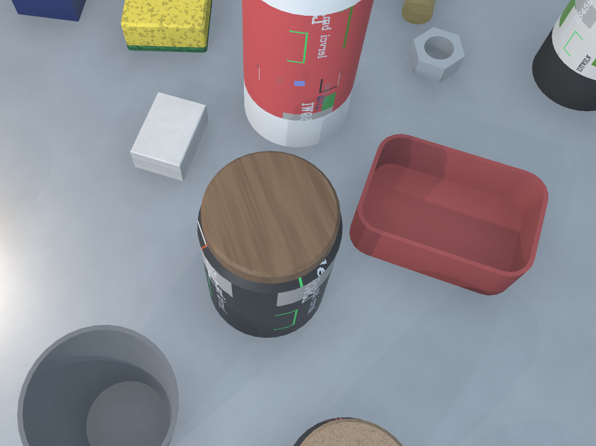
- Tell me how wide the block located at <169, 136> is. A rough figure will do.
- 5 cm.
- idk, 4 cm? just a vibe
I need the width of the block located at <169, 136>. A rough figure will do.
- 5 cm.
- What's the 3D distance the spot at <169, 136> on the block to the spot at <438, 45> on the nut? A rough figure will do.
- 25 cm.
